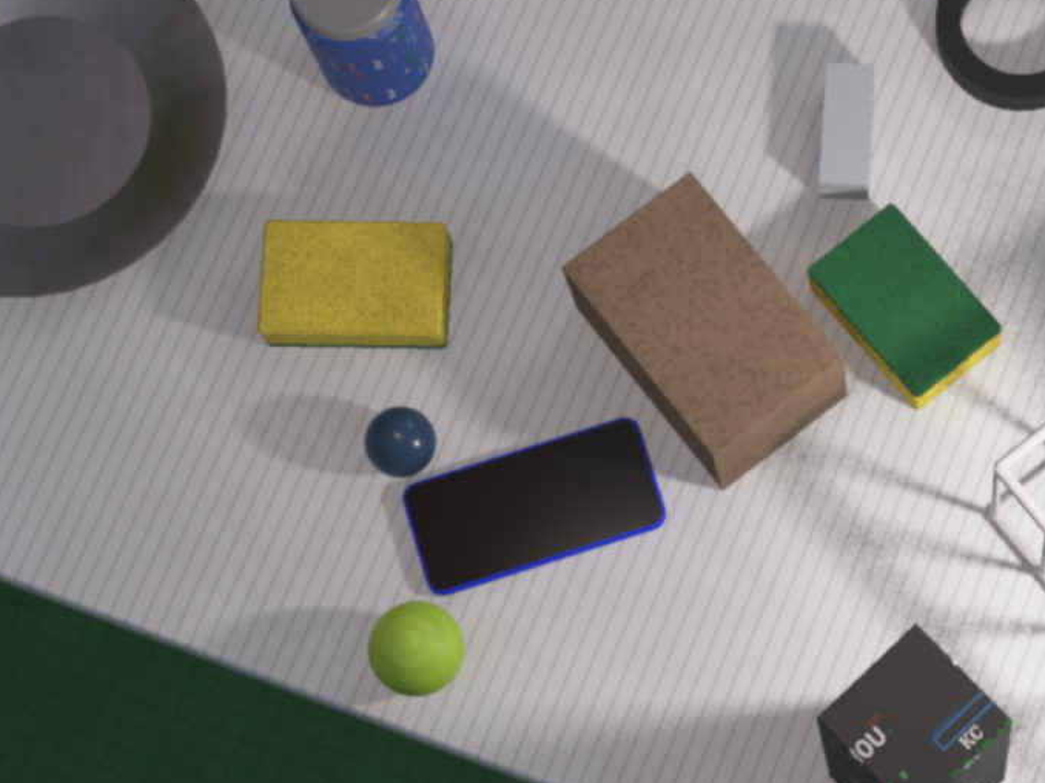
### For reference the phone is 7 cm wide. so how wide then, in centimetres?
7 cm

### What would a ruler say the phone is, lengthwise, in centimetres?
~14 cm

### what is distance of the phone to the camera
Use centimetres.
~186 cm

